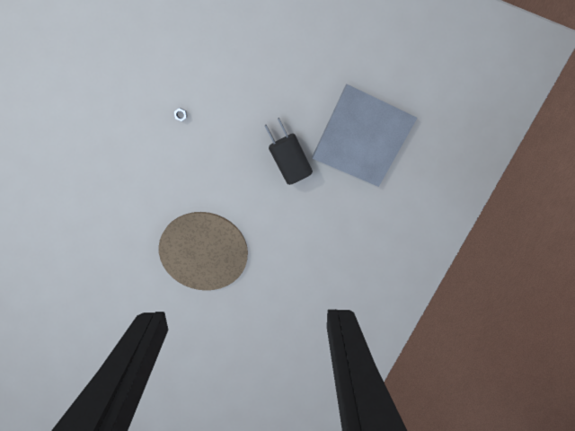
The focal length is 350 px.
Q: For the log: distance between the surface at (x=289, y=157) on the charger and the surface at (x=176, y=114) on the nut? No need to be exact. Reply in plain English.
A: 4 inches
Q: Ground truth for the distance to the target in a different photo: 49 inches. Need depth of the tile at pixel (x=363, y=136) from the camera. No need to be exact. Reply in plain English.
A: Approximately 12 inches.
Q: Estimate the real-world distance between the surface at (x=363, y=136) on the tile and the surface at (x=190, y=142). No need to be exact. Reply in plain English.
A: It's about 6 inches.
